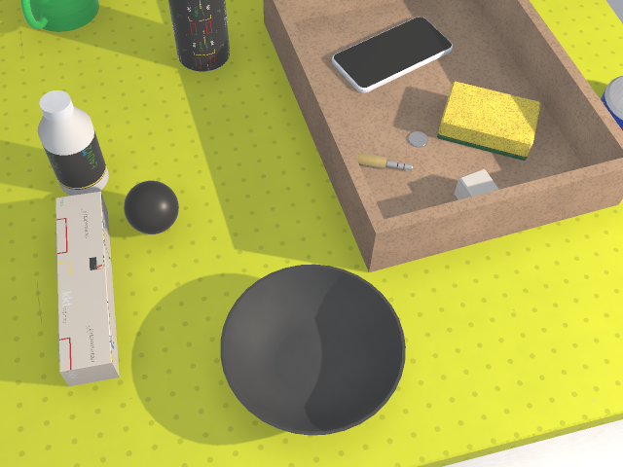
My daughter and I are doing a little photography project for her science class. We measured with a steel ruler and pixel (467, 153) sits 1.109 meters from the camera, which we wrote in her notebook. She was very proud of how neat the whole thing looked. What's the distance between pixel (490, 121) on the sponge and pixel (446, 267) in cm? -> 24.2 cm.
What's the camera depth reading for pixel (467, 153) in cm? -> 110.9 cm.
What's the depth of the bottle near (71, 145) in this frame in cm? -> 96.1 cm.
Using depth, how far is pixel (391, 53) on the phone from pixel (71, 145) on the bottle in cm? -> 53.6 cm.
